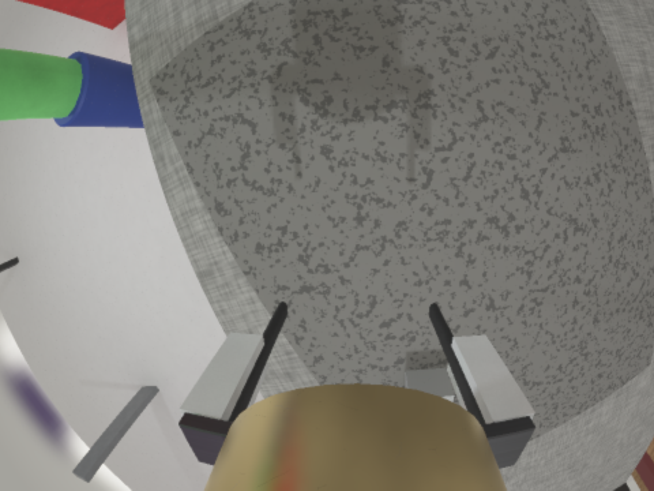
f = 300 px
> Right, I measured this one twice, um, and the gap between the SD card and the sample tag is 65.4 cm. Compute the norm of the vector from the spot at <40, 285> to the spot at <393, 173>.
Around 283.2 cm.
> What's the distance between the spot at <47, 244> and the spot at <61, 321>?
Looks like 63.8 cm.
